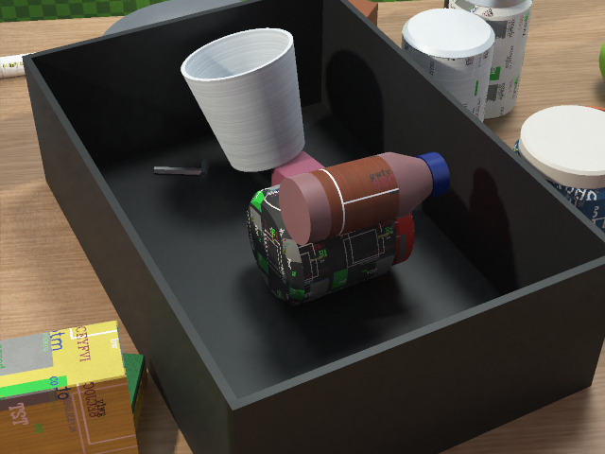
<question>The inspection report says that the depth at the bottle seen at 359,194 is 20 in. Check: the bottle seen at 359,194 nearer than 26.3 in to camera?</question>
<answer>yes</answer>
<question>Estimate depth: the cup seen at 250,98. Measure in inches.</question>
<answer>23.3 in</answer>
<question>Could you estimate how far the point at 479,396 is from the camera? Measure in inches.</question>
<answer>19.3 in</answer>
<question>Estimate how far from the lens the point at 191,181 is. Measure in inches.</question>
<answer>25.7 in</answer>
